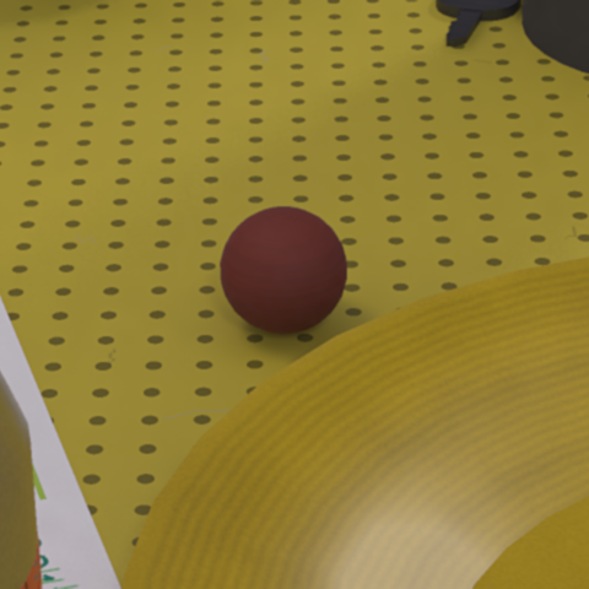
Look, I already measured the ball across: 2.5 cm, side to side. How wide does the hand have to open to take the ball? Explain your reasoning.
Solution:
Real size = 2.5 cm, as given
So the width is 2.5 cm.
